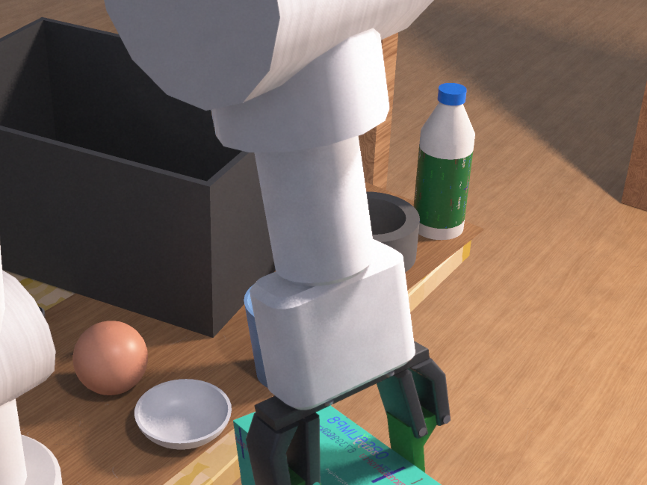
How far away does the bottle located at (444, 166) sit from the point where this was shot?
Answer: Around 1.19 meters.
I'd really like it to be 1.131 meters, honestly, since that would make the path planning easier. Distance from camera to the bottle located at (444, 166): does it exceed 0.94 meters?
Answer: yes
